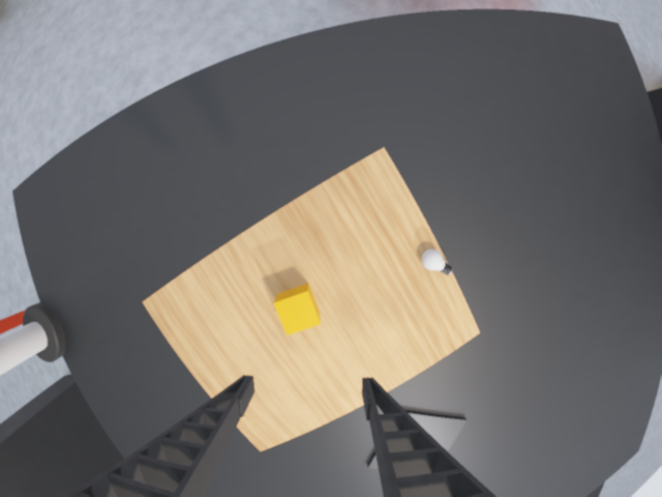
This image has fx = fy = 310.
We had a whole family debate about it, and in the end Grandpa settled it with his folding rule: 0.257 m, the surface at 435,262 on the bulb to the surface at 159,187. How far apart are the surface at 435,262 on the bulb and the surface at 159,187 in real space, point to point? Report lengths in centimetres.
25.7
